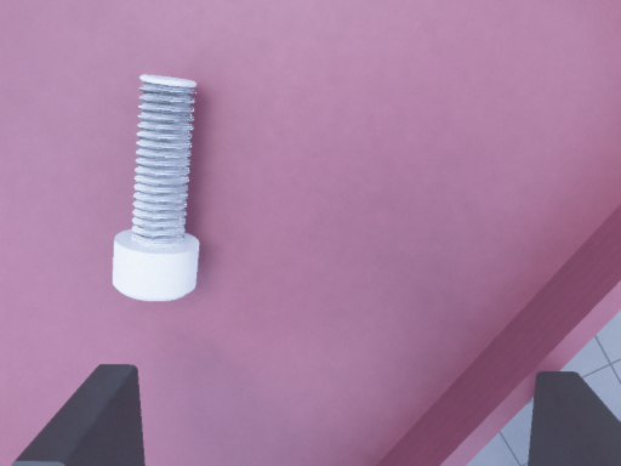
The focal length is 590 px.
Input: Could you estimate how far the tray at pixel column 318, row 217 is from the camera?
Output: 13.9 centimetres
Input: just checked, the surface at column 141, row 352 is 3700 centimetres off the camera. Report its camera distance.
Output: That 3700 centimetres doesn't fit this picture. I'd estimate 15.2 centimetres.
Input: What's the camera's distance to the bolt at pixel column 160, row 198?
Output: 12.7 centimetres
